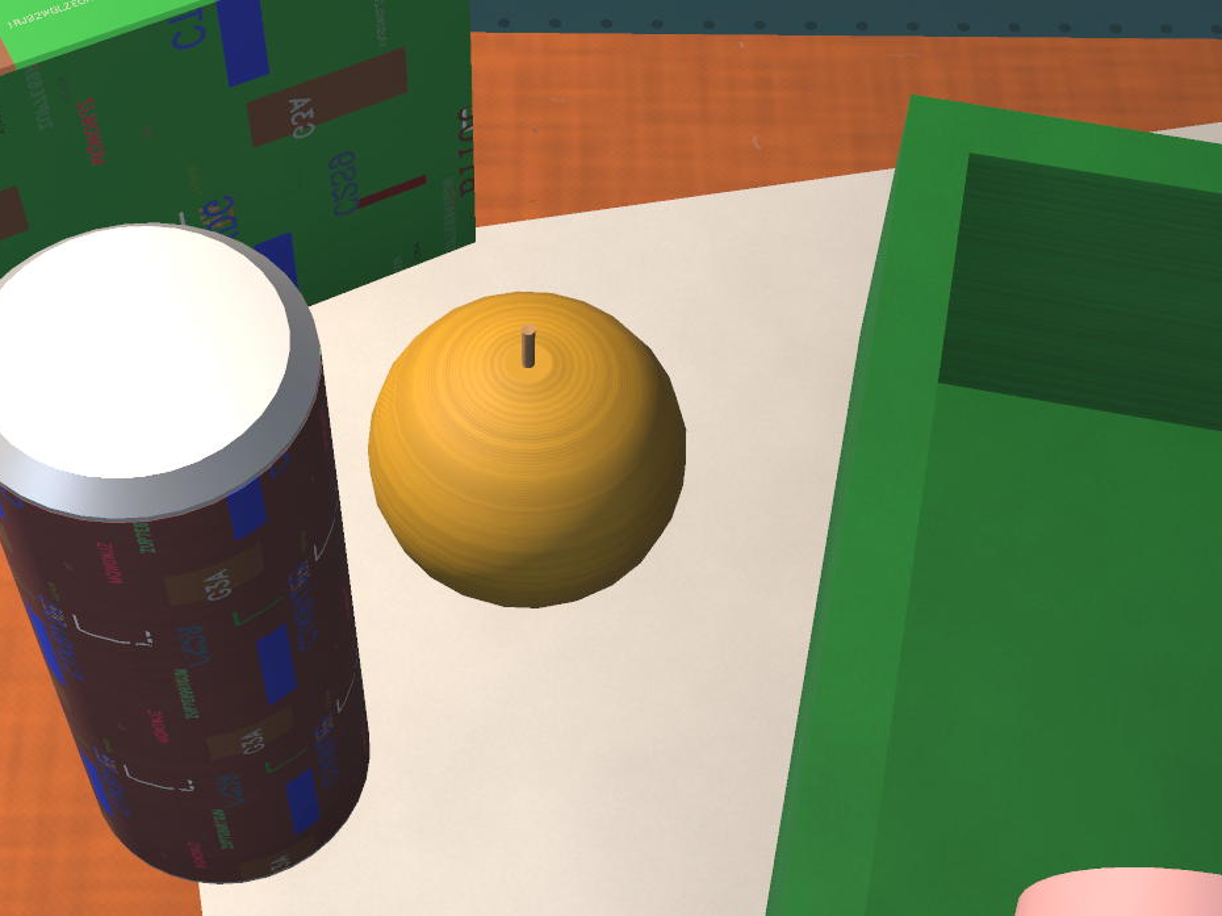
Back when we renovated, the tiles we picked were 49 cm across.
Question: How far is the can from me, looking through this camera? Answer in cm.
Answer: 31.1 cm

